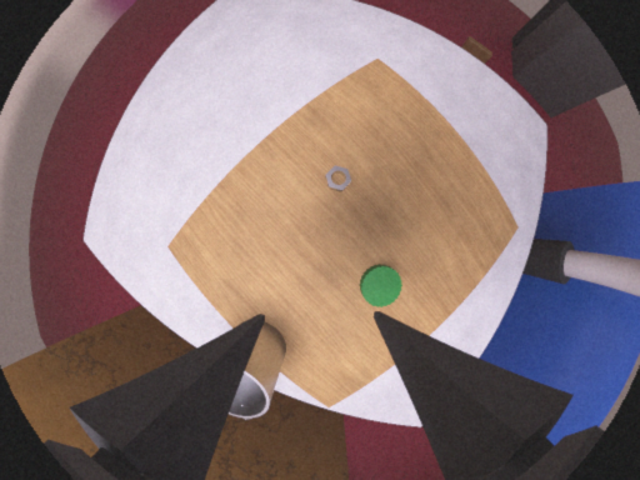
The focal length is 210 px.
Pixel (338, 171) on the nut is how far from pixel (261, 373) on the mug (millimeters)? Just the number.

225

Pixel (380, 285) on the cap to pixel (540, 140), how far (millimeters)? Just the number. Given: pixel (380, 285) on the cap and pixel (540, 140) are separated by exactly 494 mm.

494

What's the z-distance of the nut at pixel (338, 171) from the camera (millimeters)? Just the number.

256

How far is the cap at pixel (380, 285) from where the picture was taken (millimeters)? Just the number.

253

